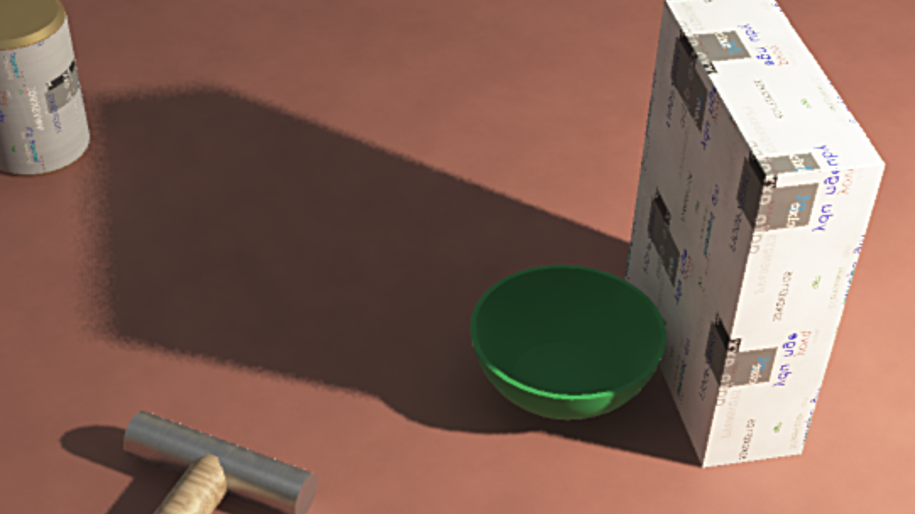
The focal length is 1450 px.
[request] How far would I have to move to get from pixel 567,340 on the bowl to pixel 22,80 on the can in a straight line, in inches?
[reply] That's roughly 15.7 in.
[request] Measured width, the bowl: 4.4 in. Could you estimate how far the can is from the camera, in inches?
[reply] Depth: 37.5 in.
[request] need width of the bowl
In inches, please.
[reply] The stated value is 4.4 in.
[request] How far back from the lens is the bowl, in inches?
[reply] 34.7 in from the camera.
